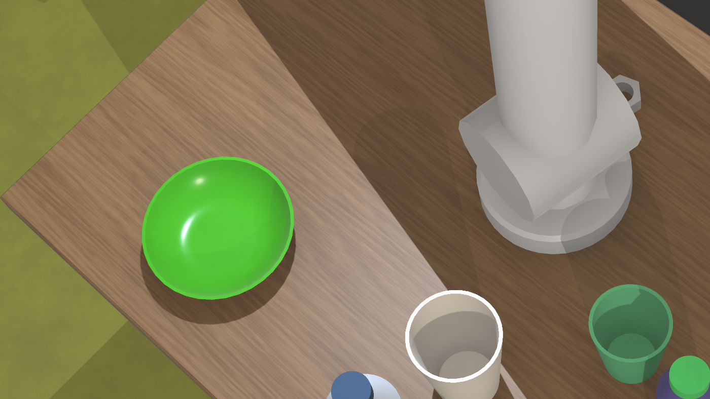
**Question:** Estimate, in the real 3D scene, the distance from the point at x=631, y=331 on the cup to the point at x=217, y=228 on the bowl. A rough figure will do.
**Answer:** 38 centimeters

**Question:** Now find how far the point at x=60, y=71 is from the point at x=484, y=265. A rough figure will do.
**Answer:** 118 centimeters

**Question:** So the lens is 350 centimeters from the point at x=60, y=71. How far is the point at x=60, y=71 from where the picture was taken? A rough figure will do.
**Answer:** 350 centimeters

